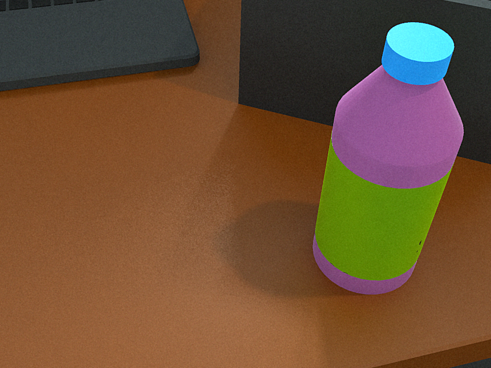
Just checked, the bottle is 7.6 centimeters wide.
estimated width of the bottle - 7.6 centimeters.
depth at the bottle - 38.6 centimeters.
